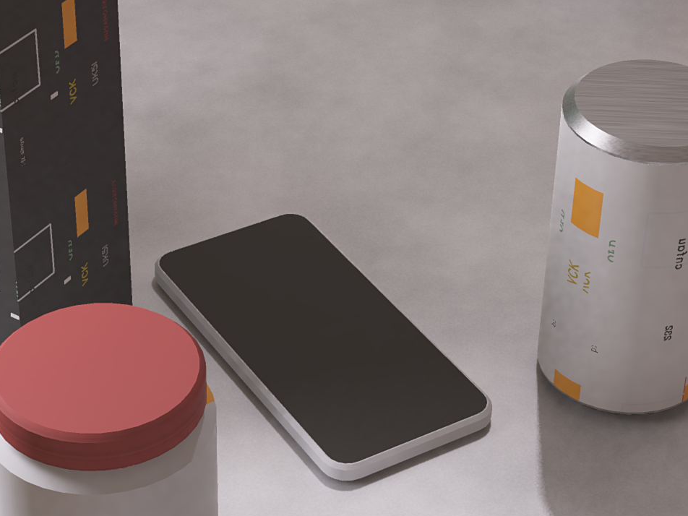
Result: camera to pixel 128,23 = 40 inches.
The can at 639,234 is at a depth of 28.8 inches.
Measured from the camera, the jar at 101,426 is 24.3 inches away.
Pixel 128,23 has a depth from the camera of 40 inches.
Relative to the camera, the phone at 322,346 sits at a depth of 31.7 inches.
